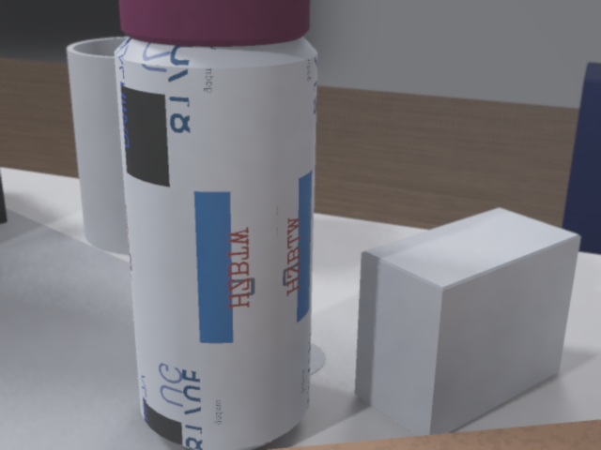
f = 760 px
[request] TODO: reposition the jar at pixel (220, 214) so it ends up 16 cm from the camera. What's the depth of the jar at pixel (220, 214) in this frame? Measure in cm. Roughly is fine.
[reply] around 22 cm
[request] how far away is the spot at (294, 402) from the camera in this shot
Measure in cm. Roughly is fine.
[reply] around 26 cm
